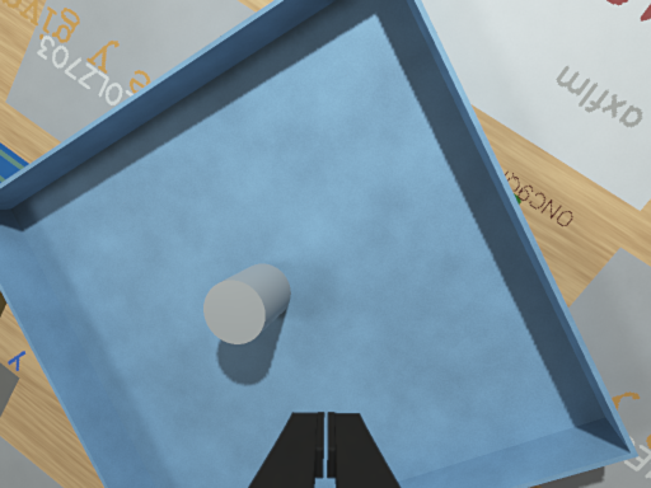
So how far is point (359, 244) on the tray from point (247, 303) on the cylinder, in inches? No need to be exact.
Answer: I get 3 inches.
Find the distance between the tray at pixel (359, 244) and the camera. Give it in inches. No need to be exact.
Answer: The camera is 11 inches from the tray at pixel (359, 244).
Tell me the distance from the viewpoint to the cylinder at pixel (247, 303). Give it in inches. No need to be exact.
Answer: Close to 9 inches.
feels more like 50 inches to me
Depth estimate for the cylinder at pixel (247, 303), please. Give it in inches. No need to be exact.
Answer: About 9 inches from the camera.
